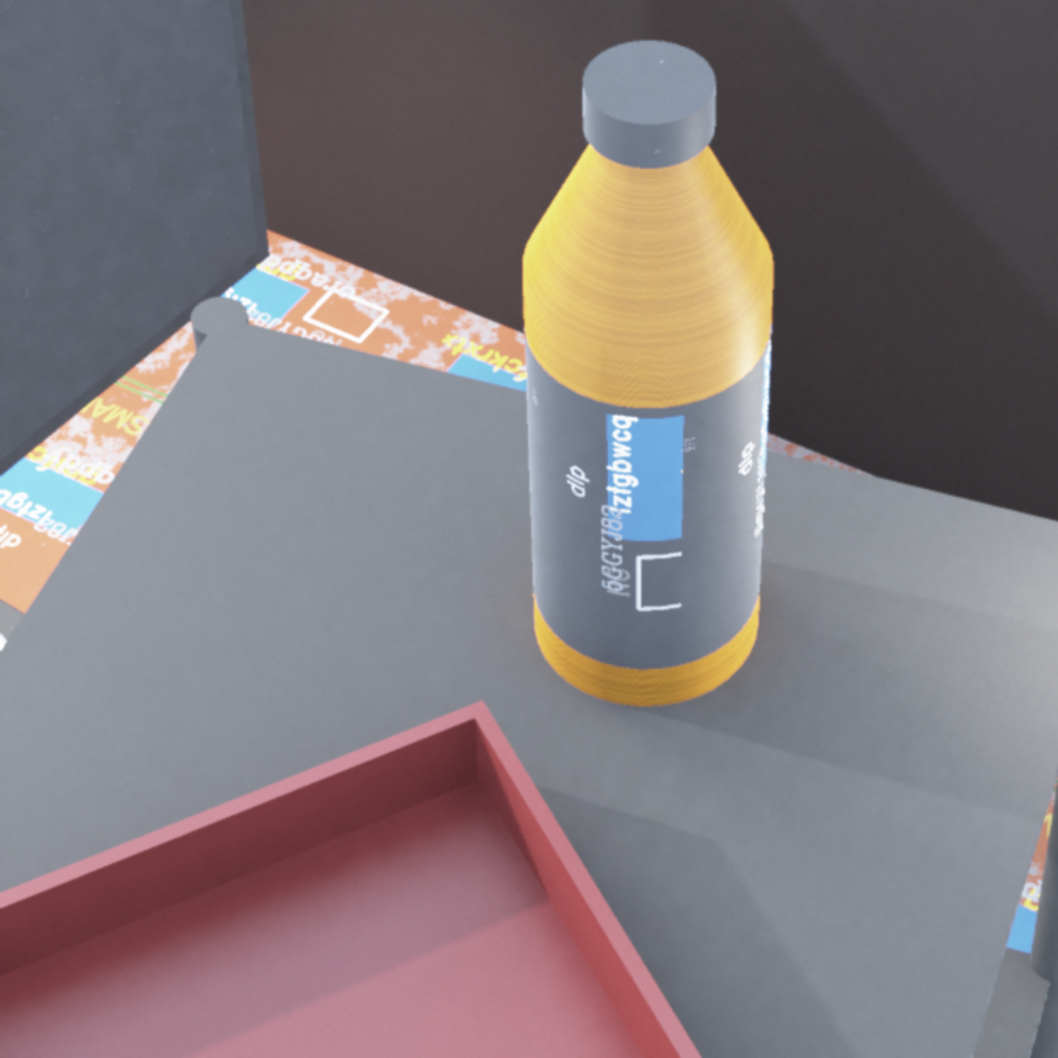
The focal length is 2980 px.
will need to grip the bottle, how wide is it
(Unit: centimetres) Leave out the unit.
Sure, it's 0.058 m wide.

5.8

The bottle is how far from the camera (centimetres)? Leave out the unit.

69.9

